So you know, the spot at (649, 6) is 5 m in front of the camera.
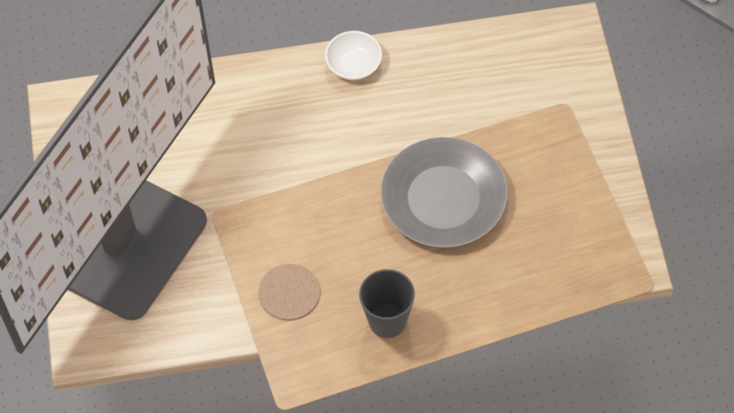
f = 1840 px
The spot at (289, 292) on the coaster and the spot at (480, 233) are 0.38 m apart.
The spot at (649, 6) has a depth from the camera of 5 m.
